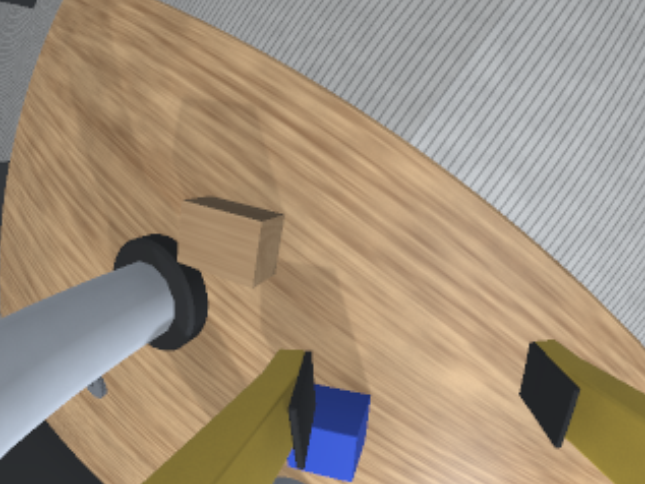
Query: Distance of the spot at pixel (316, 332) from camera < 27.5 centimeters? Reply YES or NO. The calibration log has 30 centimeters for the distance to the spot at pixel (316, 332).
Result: NO.
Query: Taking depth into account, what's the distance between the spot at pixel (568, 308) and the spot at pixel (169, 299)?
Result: About 34.6 centimeters.
